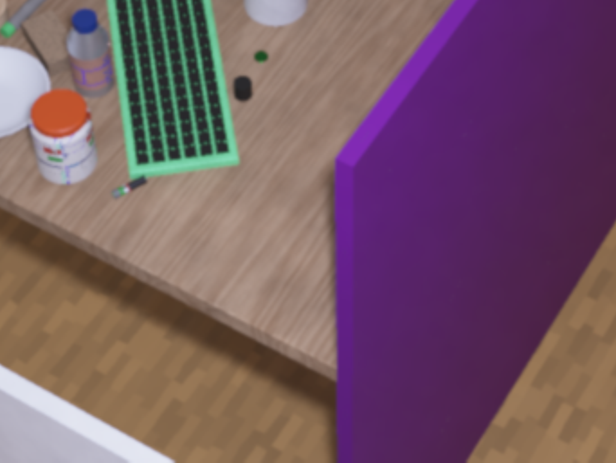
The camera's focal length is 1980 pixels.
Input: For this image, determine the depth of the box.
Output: About 8 ft.
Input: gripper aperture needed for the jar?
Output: Close to 0.2 ft.
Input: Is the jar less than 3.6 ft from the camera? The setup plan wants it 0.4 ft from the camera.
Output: No
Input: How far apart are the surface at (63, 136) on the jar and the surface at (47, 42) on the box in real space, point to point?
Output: roughly 0.7 ft
